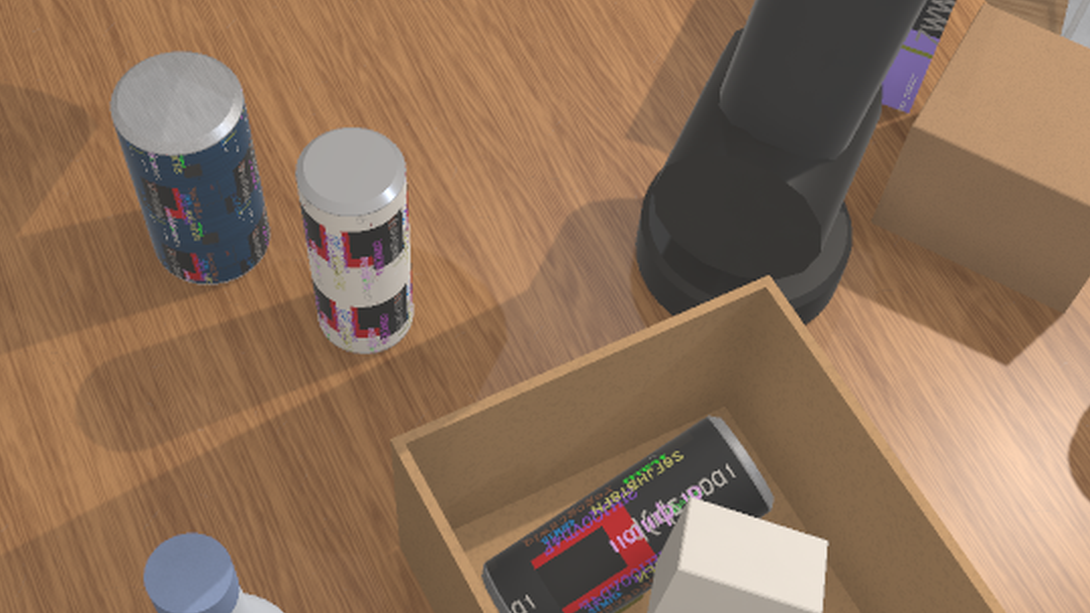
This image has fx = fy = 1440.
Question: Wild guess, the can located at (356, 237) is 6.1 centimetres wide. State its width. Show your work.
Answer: Distance from the camera ≈ 71.6 cm
Opposite edges: (308, 243), (409, 237)
Apparent size = √((409 − 308)² + (243 − 237)²) = 101 px
Actual size = distance from the camera × apparent size ÷ focal length = 71.6 × 101 ÷ 1440 = 5.0 cm
